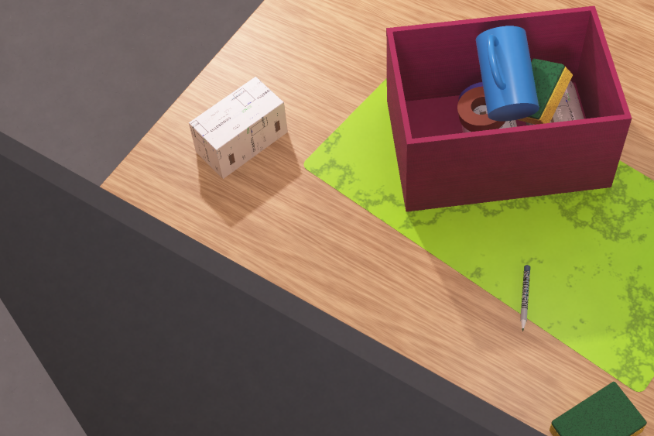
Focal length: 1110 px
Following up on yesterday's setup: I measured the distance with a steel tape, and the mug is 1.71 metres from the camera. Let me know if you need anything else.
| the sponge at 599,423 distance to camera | 1.57 metres |
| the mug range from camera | 1.71 metres |
